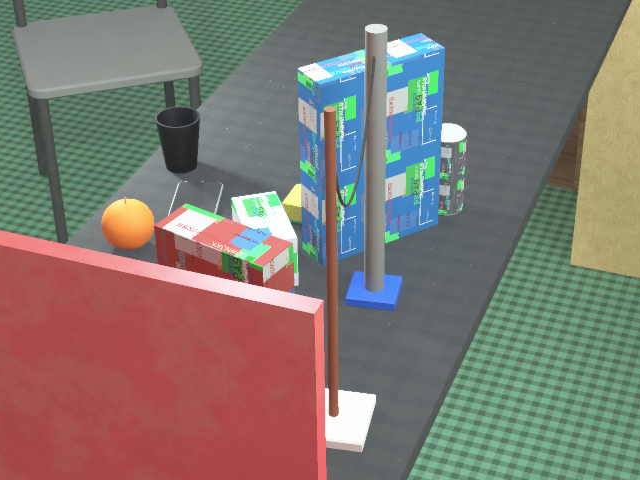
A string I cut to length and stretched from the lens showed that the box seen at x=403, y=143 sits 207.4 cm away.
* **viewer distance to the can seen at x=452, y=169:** 217 cm
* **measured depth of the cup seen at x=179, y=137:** 230.3 cm
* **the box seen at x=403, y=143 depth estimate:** 207.4 cm
